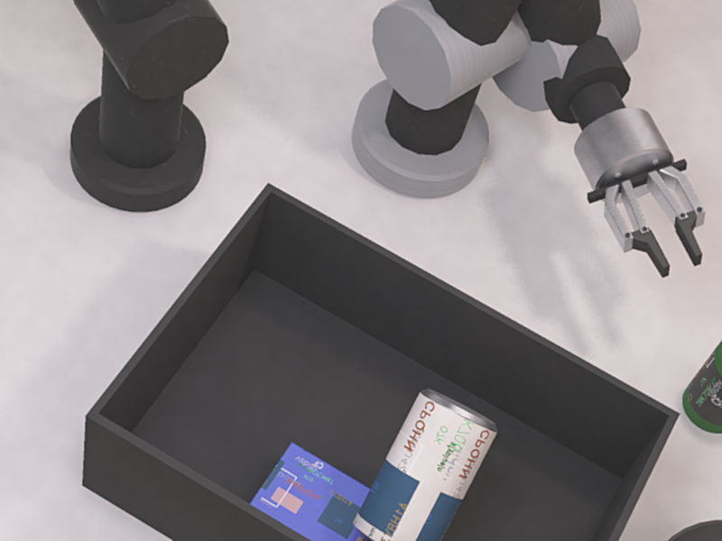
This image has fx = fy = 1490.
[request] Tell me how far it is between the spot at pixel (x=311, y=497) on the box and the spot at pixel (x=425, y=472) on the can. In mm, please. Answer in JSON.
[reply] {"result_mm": 113}
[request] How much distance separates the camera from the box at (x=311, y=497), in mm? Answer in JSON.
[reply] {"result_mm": 1172}
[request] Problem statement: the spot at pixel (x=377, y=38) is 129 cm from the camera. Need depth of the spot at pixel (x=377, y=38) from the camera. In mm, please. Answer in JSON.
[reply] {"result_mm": 1290}
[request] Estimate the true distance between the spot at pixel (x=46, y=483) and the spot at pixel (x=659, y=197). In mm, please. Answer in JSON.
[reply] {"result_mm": 555}
